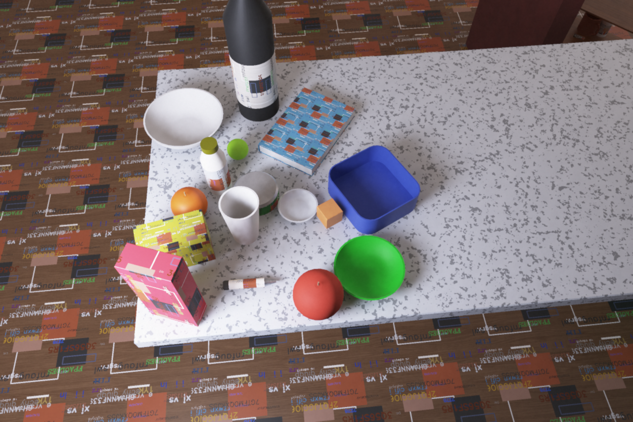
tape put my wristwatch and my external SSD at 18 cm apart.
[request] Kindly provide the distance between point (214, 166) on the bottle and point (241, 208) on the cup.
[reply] 8.8 cm
